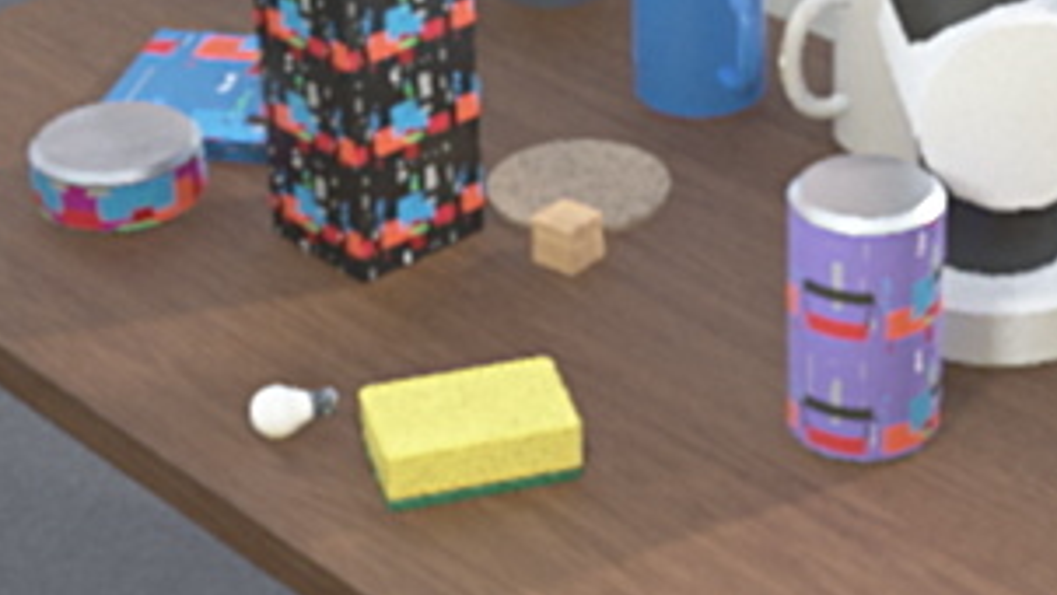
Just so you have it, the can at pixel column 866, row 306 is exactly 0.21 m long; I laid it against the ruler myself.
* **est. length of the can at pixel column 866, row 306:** 0.21 m
